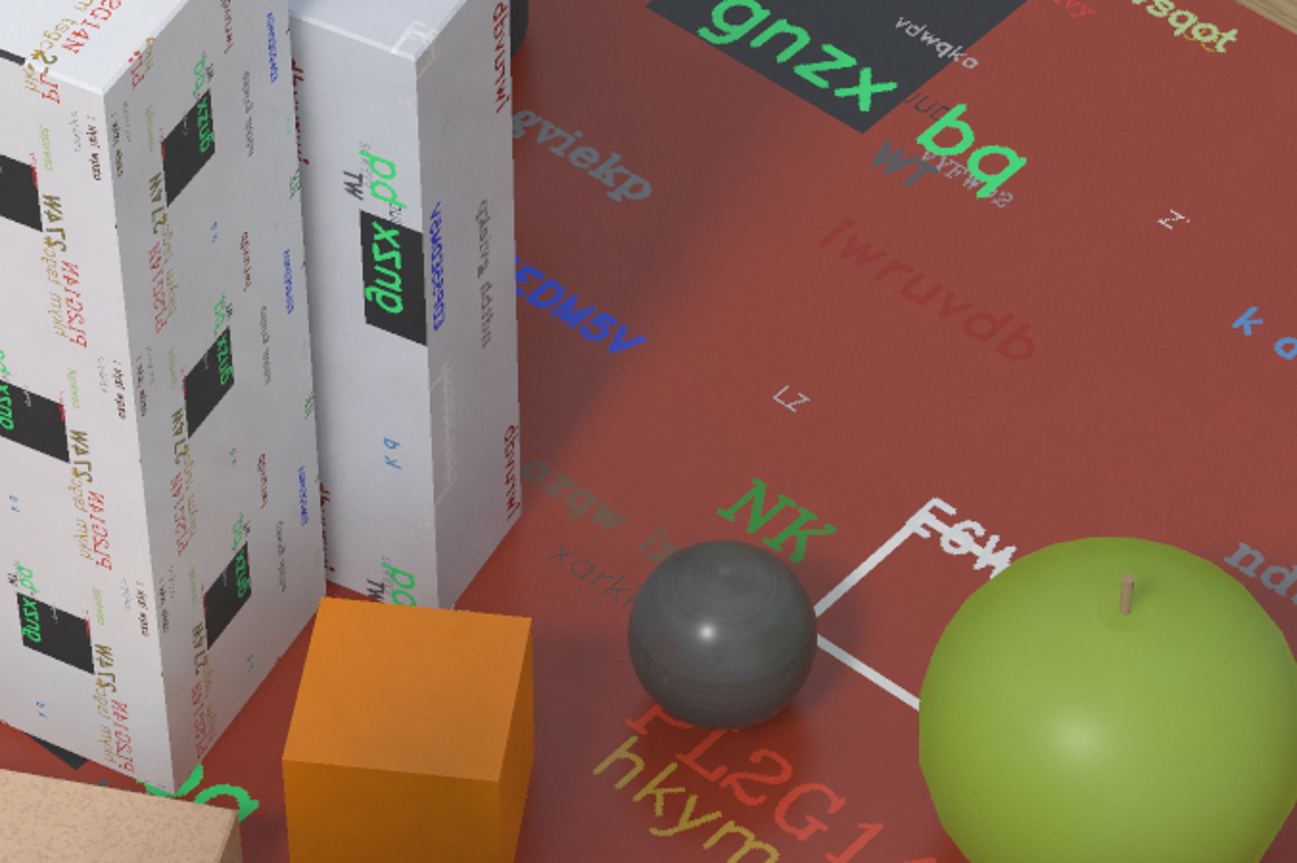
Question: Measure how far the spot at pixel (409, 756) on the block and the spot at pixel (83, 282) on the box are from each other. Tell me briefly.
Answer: Approximately 13.1 cm.

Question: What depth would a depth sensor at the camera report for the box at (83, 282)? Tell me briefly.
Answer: I'd say 100.4 cm.

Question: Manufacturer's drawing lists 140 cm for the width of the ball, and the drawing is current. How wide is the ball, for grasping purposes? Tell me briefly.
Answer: About 4.2 cm, going by the photo. Is 140 cm a typo?

